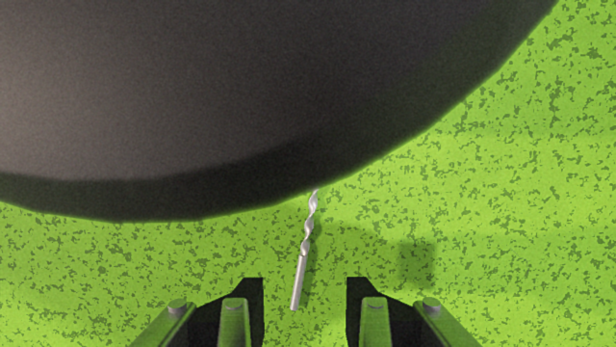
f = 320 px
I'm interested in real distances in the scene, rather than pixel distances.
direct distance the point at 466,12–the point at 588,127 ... 163 millimeters.
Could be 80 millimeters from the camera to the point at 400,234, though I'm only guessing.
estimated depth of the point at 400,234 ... 146 millimeters.
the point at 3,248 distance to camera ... 153 millimeters.
